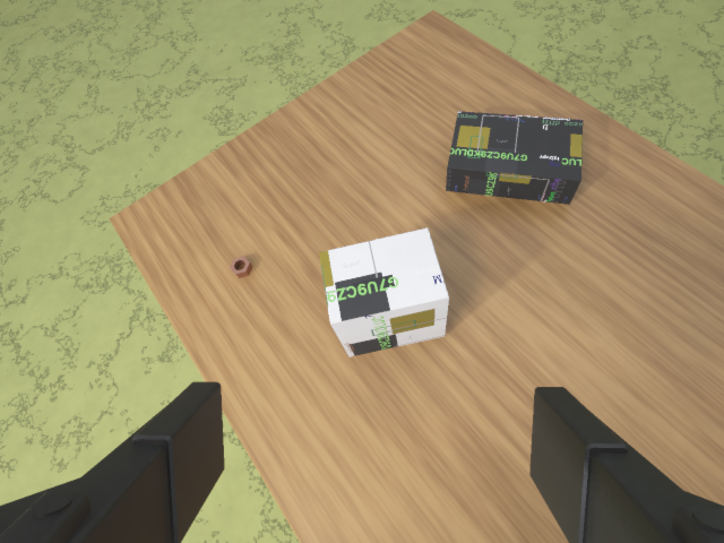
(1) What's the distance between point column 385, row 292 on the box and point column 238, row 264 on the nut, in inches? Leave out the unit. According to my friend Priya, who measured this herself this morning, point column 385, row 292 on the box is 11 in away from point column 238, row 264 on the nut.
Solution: 11
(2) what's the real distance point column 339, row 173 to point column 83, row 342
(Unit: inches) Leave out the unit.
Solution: 70.4
